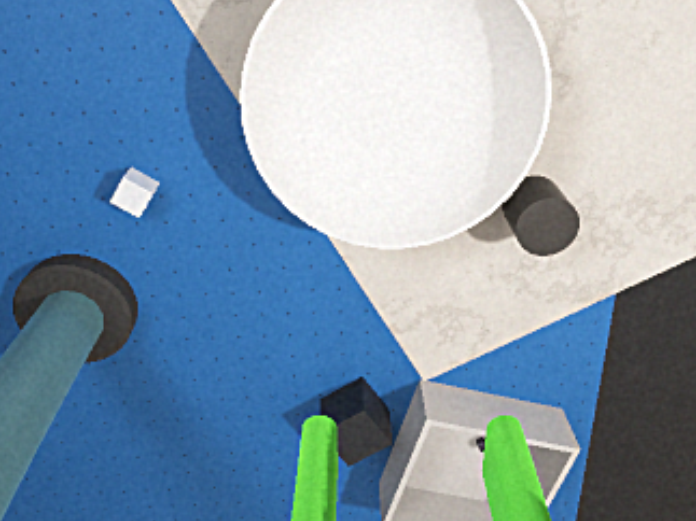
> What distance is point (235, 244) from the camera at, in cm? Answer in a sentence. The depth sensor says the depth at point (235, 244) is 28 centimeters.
The range from the camera to point (235, 244) is 28 centimeters.
